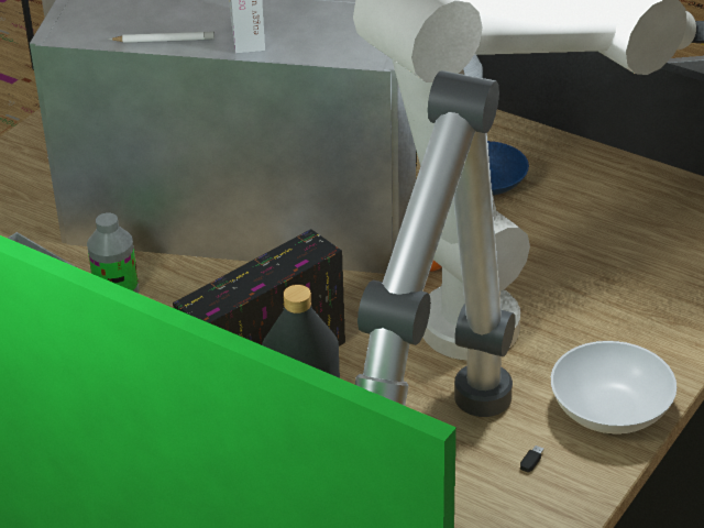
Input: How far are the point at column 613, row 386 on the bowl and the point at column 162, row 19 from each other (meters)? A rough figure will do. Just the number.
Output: 0.8
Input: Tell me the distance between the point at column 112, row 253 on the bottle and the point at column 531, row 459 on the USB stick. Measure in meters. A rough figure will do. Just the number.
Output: 0.6
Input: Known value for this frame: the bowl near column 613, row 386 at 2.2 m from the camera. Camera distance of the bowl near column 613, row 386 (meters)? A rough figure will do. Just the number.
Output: 2.2
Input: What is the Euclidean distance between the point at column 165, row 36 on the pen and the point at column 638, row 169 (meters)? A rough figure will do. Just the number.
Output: 0.8
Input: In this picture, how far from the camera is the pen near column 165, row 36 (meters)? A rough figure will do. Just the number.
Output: 2.3
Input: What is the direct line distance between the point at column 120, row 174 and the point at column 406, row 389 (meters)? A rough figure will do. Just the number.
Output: 0.7
